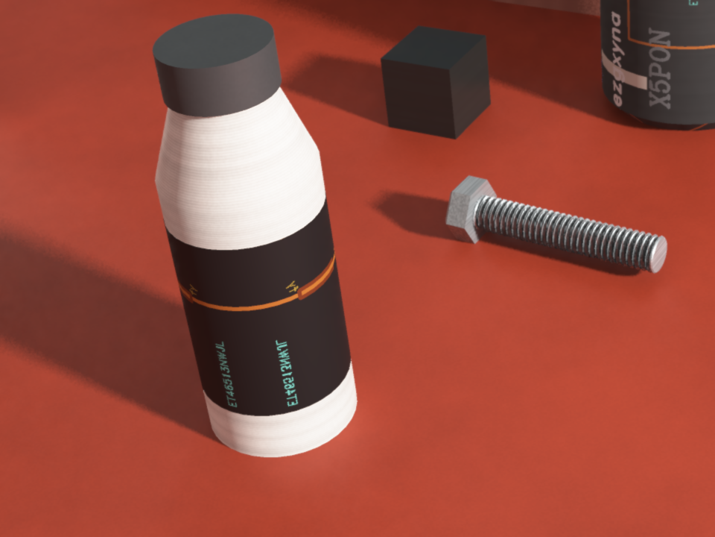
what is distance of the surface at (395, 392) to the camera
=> 418 mm
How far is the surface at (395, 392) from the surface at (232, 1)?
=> 301 mm
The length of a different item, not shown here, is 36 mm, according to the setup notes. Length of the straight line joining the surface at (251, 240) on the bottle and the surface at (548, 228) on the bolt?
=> 129 mm
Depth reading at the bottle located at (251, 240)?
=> 361 mm
